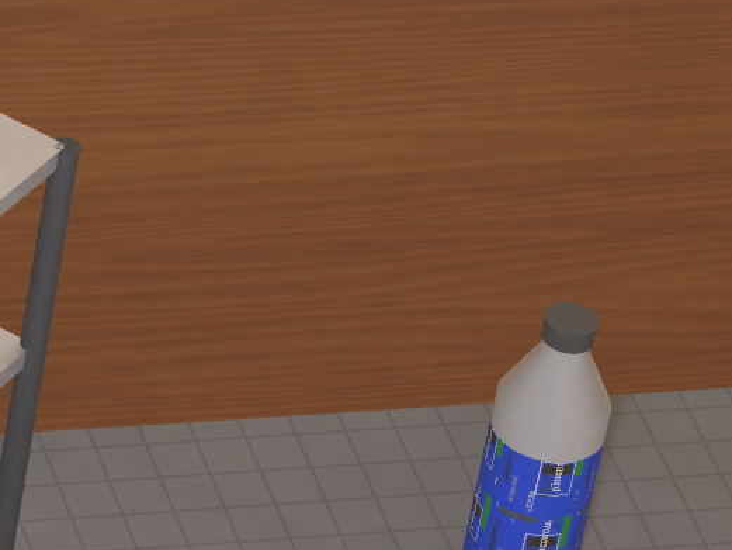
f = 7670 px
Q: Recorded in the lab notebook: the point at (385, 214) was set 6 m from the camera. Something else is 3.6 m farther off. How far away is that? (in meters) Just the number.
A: 9.6
